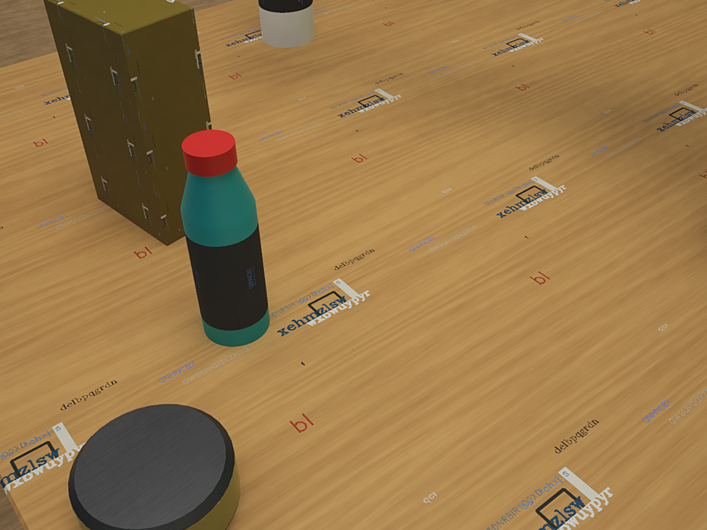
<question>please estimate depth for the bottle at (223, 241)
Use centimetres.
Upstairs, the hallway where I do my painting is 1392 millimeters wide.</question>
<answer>In camera coordinates, the bottle at (223, 241) has a depth of 46.1 cm.</answer>
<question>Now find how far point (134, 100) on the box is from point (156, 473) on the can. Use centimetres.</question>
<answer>The 3D distance between point (156, 473) on the can and point (134, 100) on the box comes to 25.2 cm.</answer>
